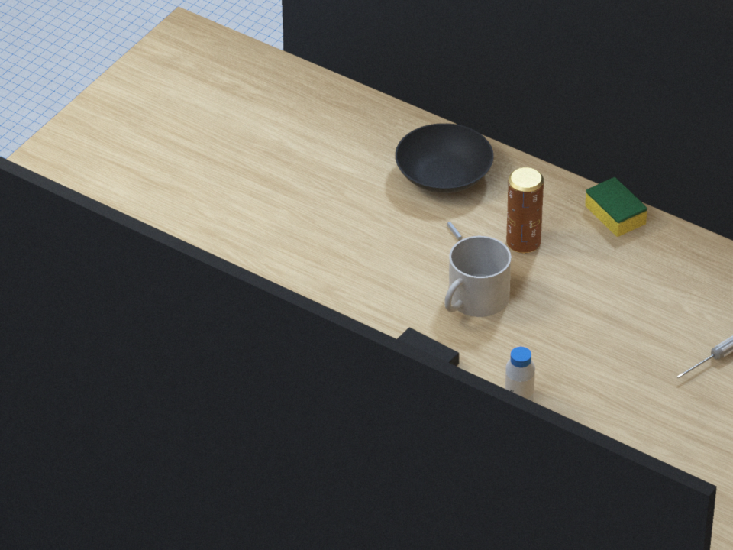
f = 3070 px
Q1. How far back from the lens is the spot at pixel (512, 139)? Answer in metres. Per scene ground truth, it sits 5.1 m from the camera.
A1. 5.1 m

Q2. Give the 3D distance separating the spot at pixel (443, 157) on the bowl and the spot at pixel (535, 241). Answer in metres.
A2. Roughly 0.24 m

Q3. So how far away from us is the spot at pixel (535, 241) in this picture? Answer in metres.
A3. Roughly 4.47 m

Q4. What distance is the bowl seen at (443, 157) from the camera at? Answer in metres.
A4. Roughly 4.63 m

